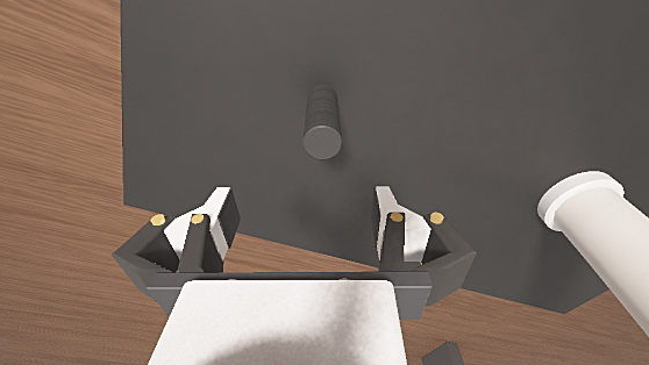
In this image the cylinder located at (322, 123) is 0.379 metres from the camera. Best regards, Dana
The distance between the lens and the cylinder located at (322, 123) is 0.379 metres.
